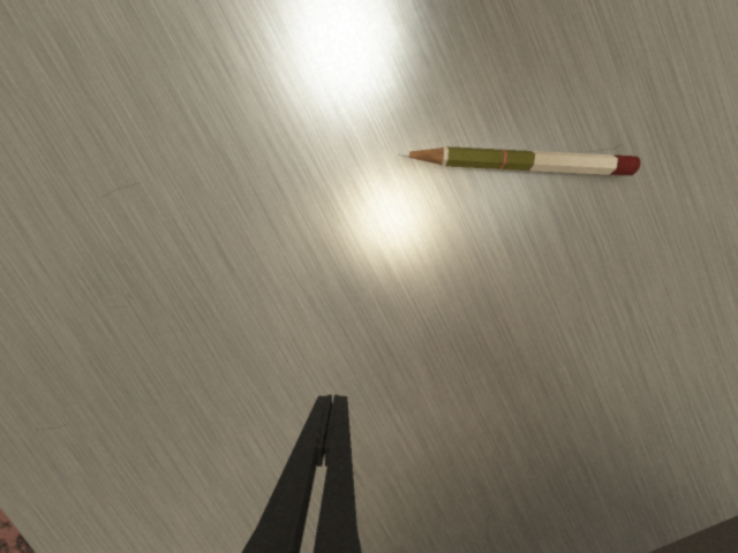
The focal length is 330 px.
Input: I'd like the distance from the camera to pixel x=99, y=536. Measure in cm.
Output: 21.1 centimetres
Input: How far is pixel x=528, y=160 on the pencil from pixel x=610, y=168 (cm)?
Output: 4.3 centimetres
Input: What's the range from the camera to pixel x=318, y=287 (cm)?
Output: 18.7 centimetres
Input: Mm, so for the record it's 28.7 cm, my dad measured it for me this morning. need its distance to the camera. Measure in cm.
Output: 28.7 centimetres
